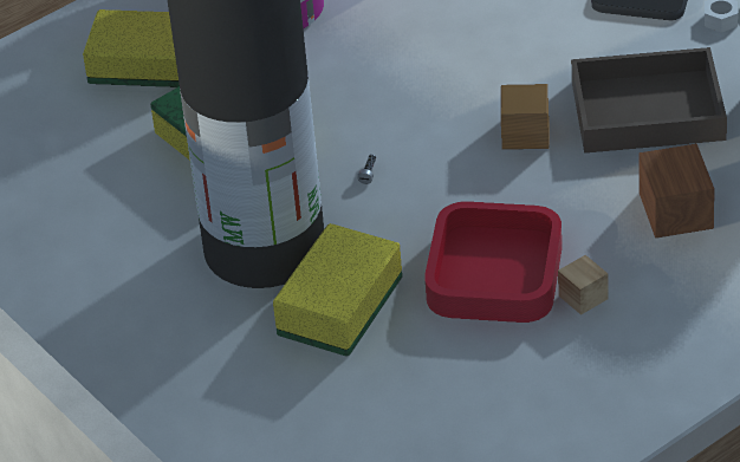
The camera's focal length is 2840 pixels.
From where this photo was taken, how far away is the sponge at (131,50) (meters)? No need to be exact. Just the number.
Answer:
2.2
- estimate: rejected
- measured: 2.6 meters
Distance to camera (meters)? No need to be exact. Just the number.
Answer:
2.6
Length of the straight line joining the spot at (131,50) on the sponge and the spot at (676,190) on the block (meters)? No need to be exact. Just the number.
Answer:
0.5
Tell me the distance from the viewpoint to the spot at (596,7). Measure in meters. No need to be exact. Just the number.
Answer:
2.7
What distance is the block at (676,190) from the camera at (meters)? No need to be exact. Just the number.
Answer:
2.4
